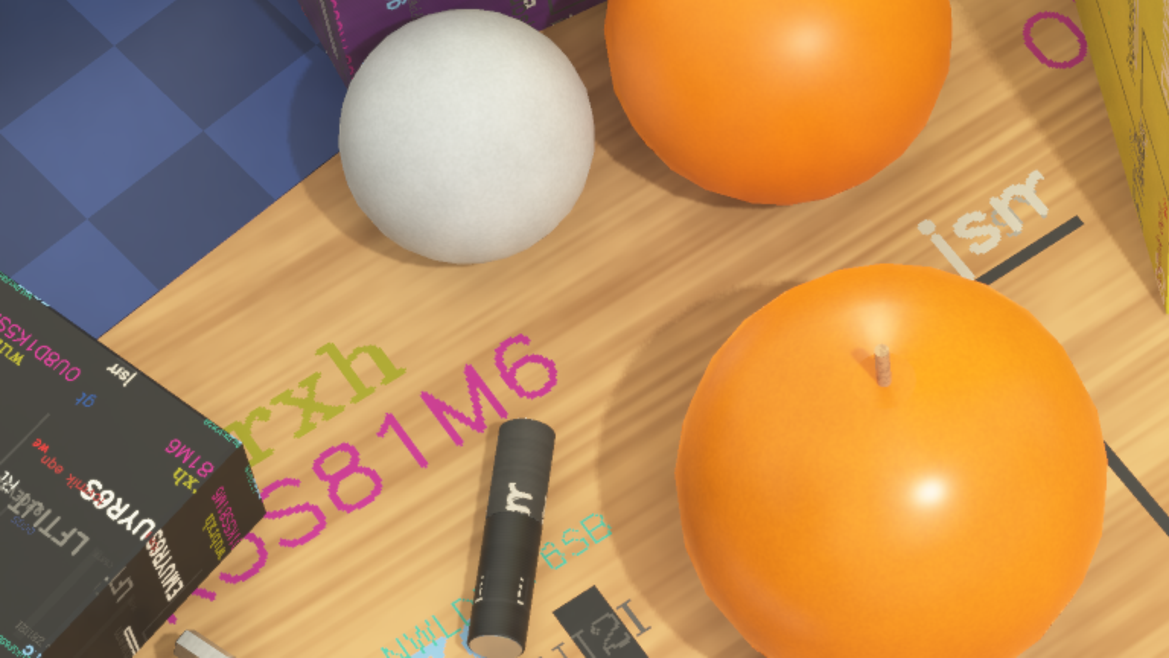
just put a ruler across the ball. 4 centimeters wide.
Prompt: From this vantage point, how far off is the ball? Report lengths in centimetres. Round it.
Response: 64

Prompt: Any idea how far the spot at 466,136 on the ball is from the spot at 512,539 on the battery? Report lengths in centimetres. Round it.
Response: 6

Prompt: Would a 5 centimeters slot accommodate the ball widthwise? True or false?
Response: True.

